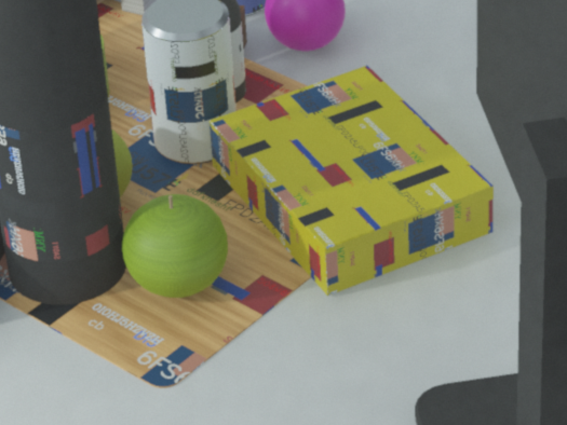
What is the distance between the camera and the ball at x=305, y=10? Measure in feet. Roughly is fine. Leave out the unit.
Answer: 6
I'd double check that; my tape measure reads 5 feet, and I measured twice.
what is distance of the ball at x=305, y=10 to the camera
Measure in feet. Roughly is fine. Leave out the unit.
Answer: 5
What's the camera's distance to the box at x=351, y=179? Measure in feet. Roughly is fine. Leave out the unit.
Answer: 5
